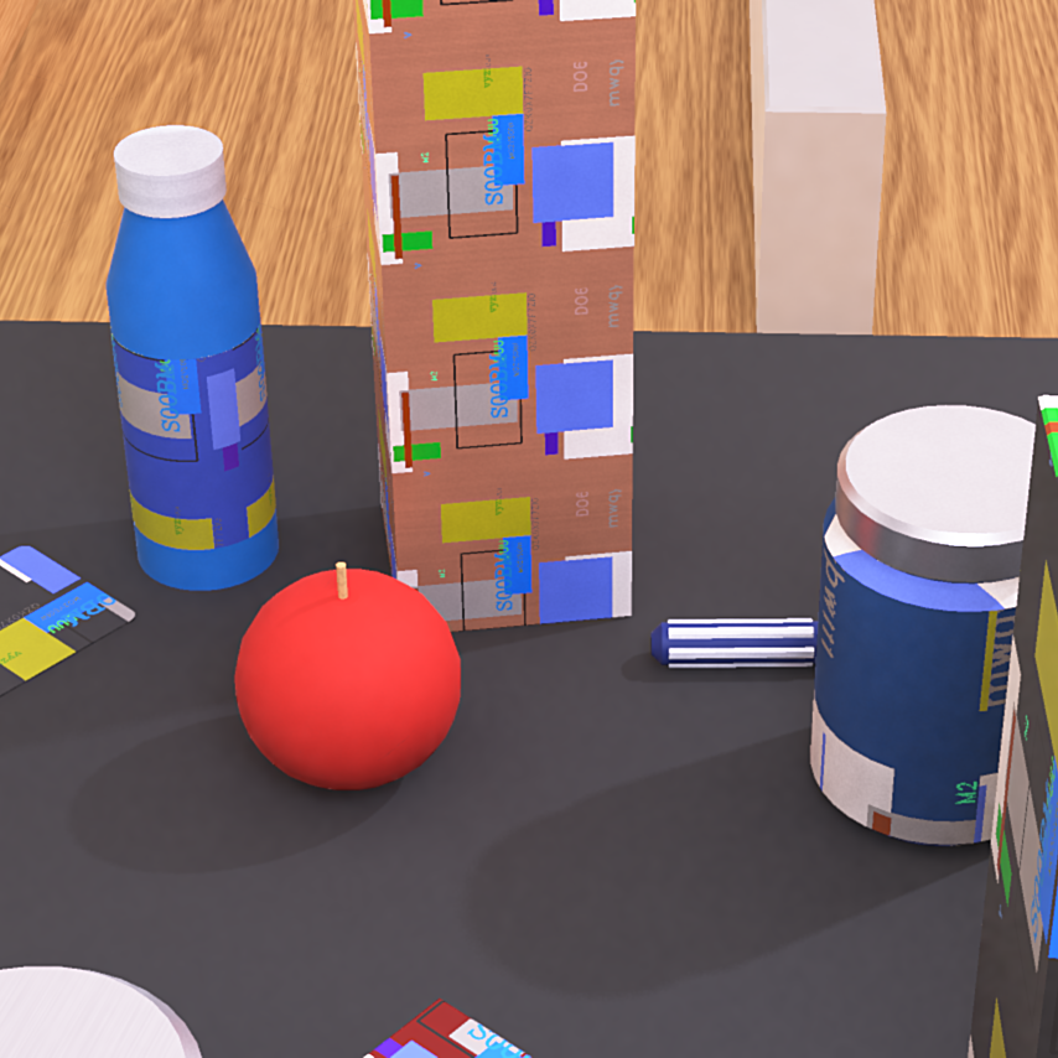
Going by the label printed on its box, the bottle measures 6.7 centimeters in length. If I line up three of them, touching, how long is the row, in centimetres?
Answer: 20.1 centimeters
